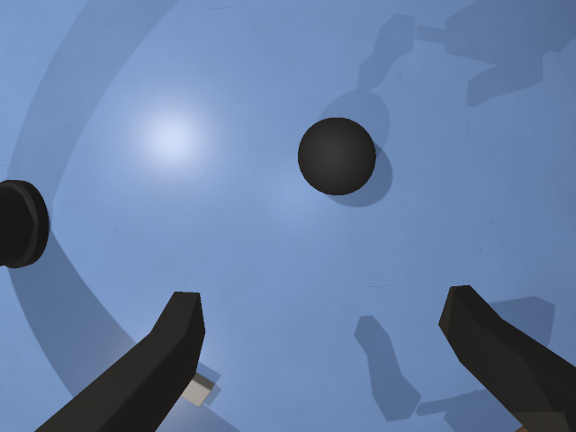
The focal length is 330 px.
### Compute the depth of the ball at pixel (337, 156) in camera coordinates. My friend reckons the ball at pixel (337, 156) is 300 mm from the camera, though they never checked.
approximately 208 mm

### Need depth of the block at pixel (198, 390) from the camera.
approximately 258 mm

